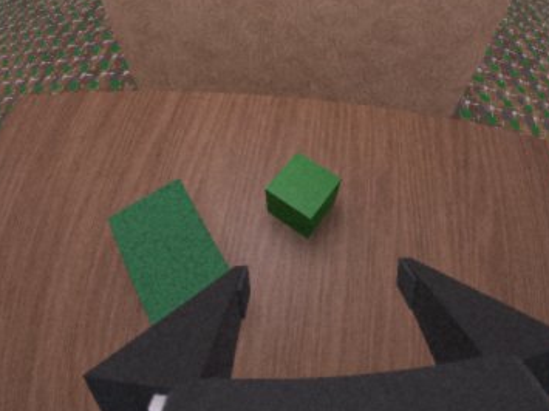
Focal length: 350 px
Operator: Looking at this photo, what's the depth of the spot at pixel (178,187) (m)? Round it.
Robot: 0.29
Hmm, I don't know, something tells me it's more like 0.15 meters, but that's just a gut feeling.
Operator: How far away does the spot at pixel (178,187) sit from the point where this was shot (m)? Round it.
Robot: 0.29
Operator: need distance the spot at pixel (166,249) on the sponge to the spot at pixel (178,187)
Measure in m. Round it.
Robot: 0.06
